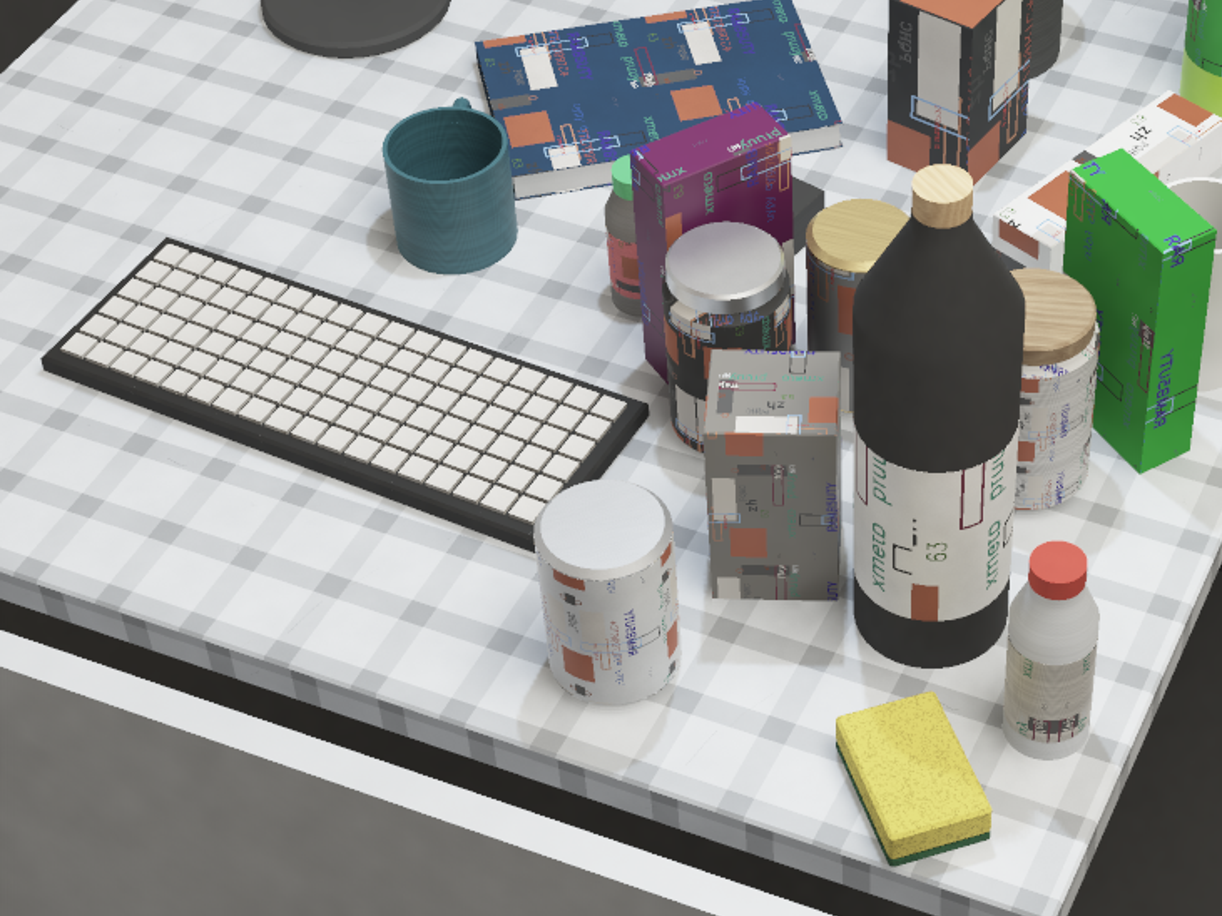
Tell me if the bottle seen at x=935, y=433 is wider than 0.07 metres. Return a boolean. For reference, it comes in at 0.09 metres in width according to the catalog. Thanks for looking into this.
true

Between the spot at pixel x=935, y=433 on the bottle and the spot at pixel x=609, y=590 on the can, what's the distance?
It comes to 0.2 metres.

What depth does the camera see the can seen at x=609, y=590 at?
1.48 metres from the camera.

